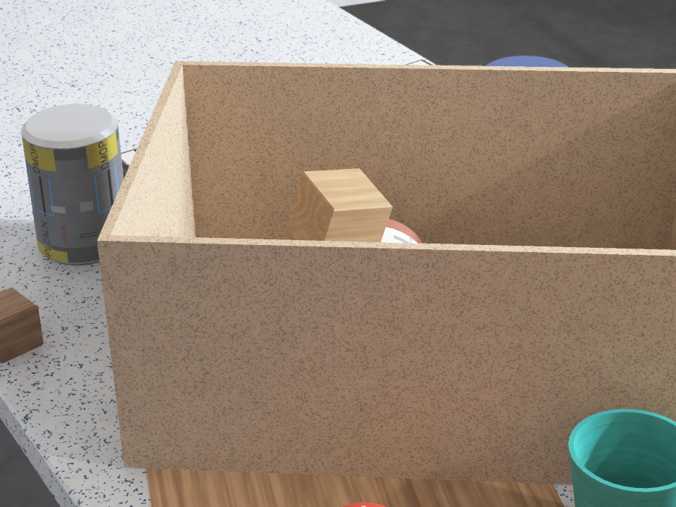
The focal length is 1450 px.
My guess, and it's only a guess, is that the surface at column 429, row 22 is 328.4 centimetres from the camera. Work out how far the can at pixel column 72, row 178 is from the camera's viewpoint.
Approx. 110.4 centimetres.
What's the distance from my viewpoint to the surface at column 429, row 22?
Approx. 328.2 centimetres.
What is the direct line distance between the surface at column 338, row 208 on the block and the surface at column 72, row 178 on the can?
Approx. 26.4 centimetres.
